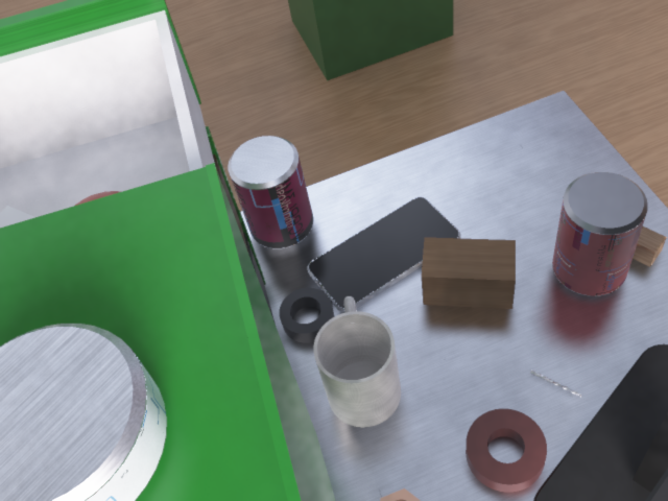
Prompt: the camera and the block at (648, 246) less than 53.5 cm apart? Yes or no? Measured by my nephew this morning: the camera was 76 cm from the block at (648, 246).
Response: No.

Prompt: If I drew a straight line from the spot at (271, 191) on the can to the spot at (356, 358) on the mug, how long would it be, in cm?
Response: Straight line: 18.7 cm.

